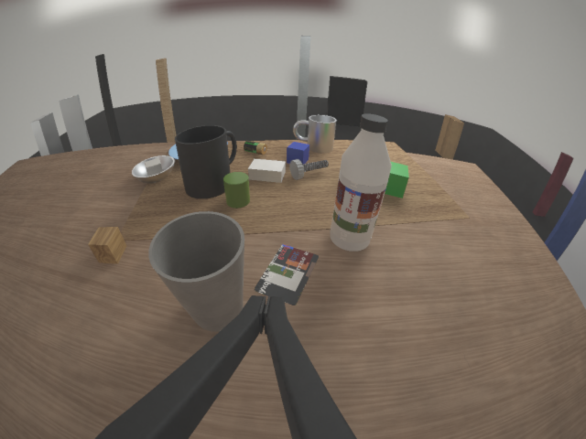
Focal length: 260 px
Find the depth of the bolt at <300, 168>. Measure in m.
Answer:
about 0.47 m
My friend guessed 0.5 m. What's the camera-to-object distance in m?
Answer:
about 0.47 m
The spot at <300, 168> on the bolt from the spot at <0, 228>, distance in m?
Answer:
about 0.751 m
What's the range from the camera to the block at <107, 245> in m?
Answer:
about 0.285 m
